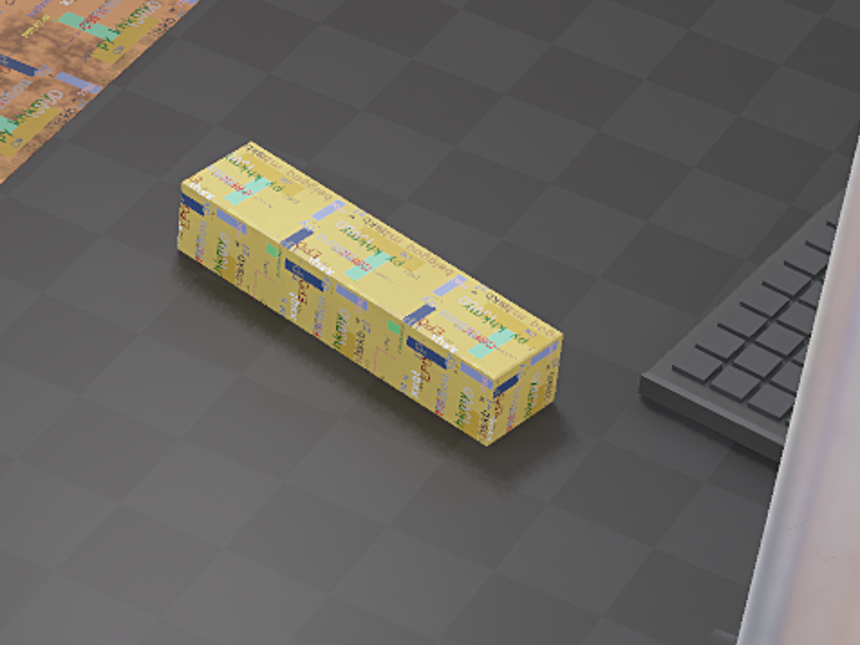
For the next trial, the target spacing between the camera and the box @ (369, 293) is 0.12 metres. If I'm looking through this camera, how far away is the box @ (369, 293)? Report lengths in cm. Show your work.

Real span ≈ 18.8 cm
Edge pixels: (190, 177), (547, 404)
Apparent span = √((547 - 190)² + (404 - 177)²) = 423 px
Focal length ≈ 4260 px
Depth = focal length · real span / apparent span = 4260 · 18.8 / 423 = 189.3 cm
